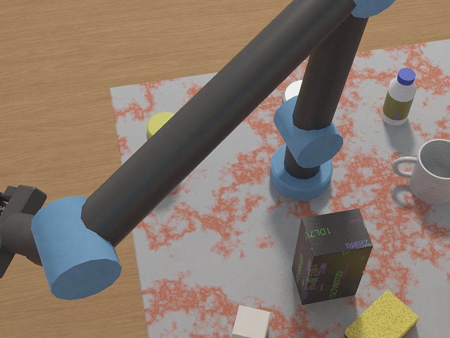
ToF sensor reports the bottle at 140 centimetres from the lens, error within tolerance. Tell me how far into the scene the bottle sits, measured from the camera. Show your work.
Distance from the camera = 140.0 cm (given)
There's nothing to calculate: the depth is 140.0 cm.
